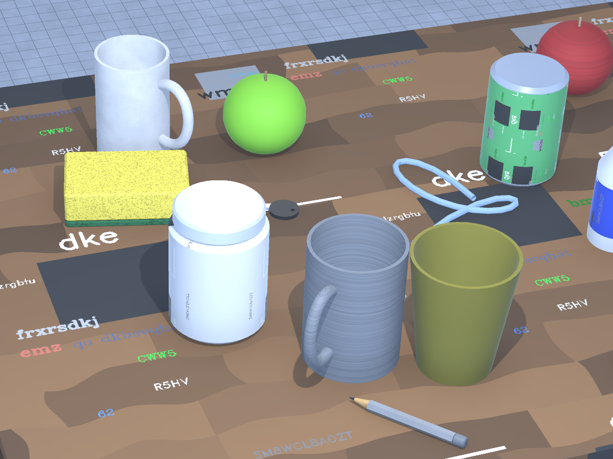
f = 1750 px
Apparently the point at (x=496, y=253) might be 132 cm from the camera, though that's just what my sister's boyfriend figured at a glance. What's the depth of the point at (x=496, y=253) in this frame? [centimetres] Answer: 143
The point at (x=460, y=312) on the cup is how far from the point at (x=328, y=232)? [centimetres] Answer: 13
